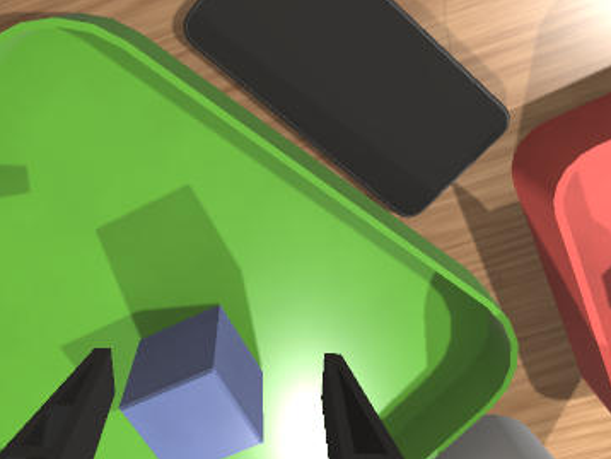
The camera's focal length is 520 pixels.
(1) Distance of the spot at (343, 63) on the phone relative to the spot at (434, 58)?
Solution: 3.9 cm
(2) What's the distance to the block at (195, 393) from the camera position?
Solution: 24 cm
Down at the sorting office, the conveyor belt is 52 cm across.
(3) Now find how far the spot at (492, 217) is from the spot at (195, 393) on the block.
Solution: 16.7 cm
